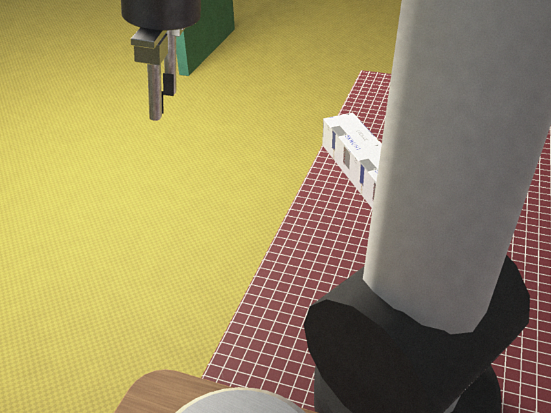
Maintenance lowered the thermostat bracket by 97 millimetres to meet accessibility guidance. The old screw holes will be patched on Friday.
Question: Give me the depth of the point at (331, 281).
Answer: 588 millimetres.

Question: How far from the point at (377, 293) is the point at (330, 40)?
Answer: 3133 millimetres.

